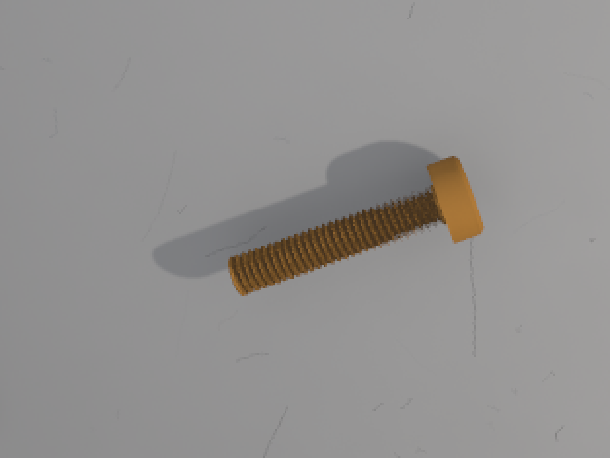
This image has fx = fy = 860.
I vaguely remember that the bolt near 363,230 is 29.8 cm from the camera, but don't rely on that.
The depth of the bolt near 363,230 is 23.6 cm.
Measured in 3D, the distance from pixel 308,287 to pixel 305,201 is 2.7 cm.
